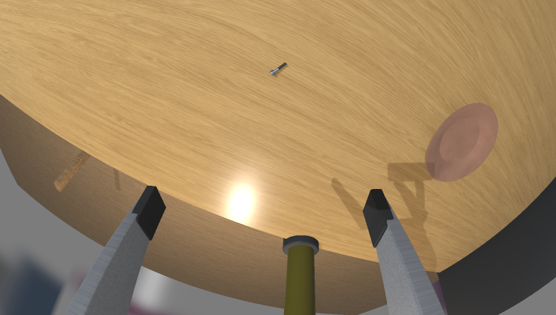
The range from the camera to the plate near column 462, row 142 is 30.7 cm.
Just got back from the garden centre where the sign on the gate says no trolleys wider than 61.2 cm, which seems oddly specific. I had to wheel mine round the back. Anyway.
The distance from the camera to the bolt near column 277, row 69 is 26.8 cm.
